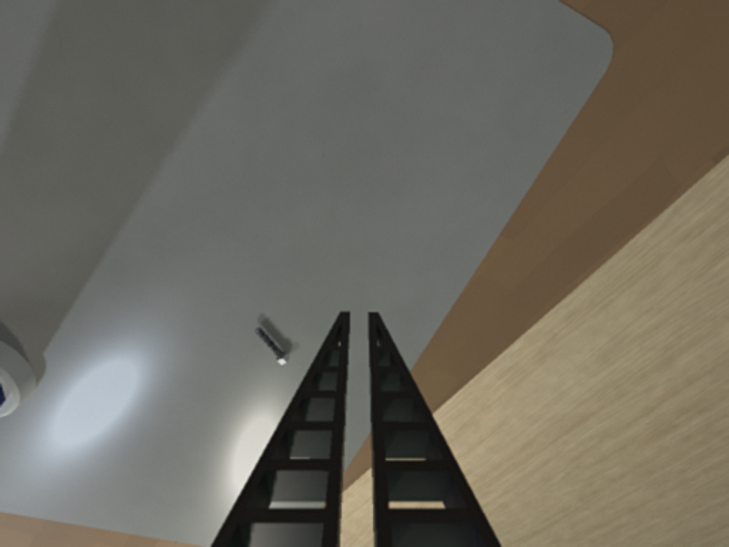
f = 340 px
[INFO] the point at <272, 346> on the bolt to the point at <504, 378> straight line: 1081mm
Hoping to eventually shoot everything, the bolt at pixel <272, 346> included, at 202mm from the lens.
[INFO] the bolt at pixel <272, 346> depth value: 290mm
